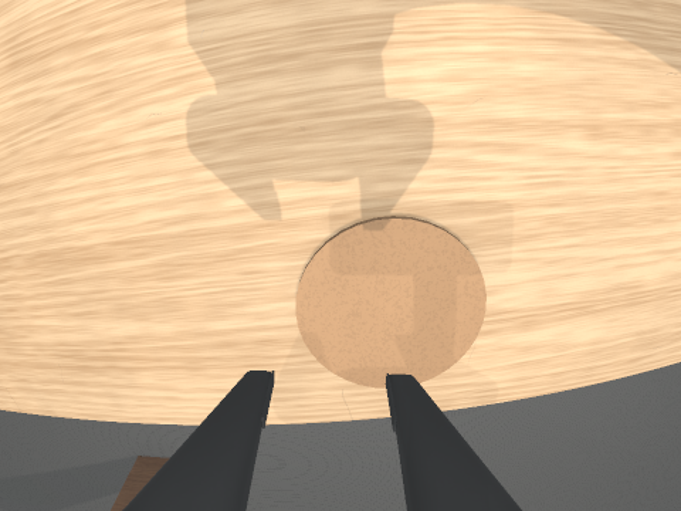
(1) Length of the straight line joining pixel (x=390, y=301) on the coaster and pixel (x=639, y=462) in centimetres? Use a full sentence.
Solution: Between pixel (x=390, y=301) on the coaster and pixel (x=639, y=462), the distance is 169.6 centimetres.
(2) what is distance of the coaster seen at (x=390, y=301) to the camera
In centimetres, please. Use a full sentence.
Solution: The depth at the coaster seen at (x=390, y=301) is 19.9 centimetres.
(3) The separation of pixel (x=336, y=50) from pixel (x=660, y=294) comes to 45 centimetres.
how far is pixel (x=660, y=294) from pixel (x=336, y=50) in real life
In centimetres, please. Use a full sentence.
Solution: The Euclidean distance from pixel (x=336, y=50) to pixel (x=660, y=294) measures 45 centimetres.
